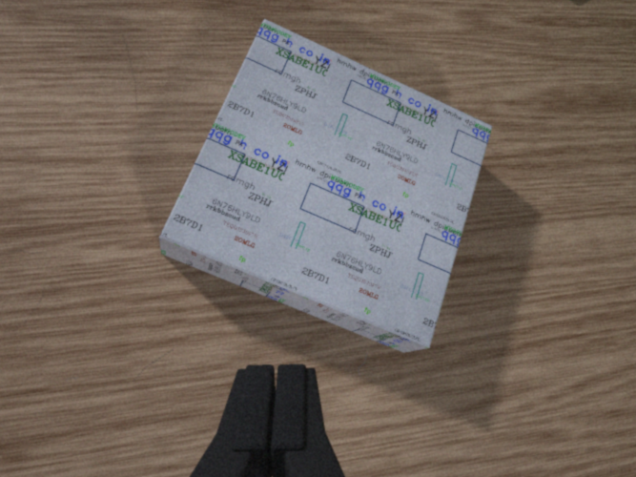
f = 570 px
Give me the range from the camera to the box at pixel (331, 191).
223 mm.
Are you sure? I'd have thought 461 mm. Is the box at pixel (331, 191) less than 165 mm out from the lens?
No.
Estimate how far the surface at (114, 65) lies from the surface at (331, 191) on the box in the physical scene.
111 mm.
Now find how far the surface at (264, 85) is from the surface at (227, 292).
85 mm.
